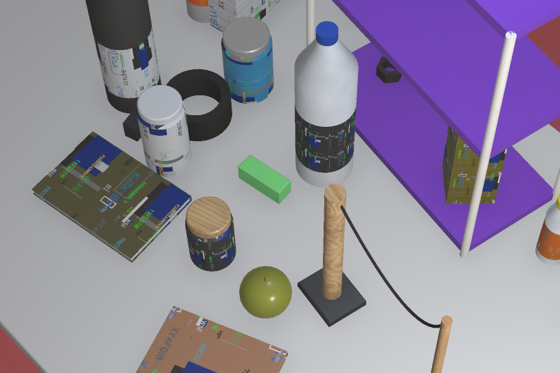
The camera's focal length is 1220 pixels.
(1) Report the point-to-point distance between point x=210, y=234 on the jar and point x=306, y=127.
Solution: It comes to 0.7 feet.
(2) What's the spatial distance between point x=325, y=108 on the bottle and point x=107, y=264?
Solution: Just about 1.3 feet.
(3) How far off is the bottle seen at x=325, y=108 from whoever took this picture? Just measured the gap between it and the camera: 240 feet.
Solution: Roughly 5.5 feet. The 240 feet figure must have the wrong number or unit.
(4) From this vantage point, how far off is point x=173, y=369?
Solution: Estimated at 5.5 feet.
